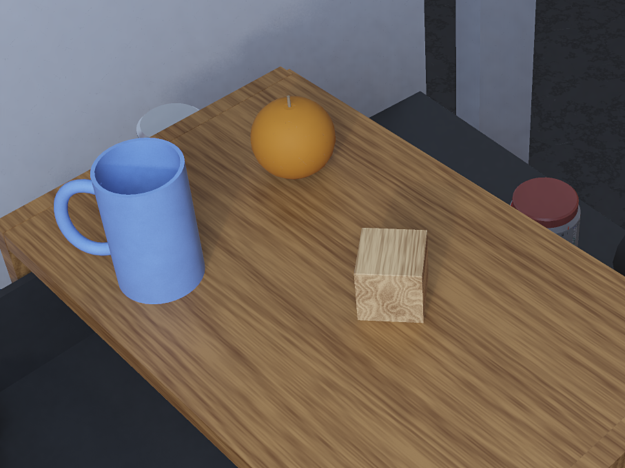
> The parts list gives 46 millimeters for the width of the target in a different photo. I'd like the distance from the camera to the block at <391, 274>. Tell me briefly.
Relative to the camera, the block at <391, 274> sits at a depth of 835 millimeters.
